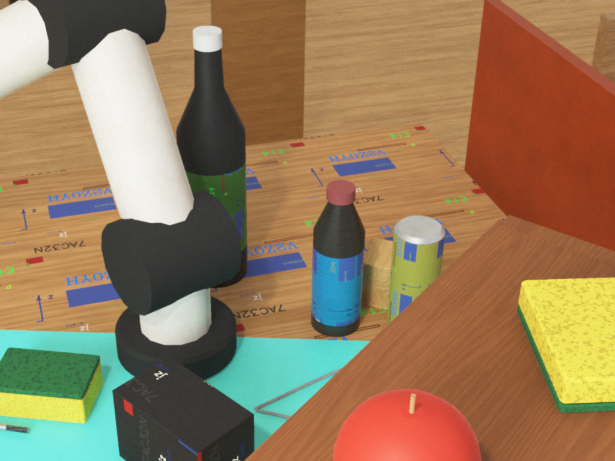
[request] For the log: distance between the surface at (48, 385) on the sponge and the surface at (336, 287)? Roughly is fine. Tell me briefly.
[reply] It comes to 31 cm.
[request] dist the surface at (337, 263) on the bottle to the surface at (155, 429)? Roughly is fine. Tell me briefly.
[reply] My estimate is 28 cm.
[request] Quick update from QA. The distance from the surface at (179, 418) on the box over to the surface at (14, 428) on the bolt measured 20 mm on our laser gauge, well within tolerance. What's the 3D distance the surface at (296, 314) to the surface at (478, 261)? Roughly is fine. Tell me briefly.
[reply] Looks like 47 cm.
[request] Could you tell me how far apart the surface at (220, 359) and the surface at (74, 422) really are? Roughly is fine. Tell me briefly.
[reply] Roughly 16 cm in a straight line.
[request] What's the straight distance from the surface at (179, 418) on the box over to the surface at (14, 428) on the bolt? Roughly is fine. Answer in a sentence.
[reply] I think there's been a mix-up: it looks like 20 cm, not 20 mm.
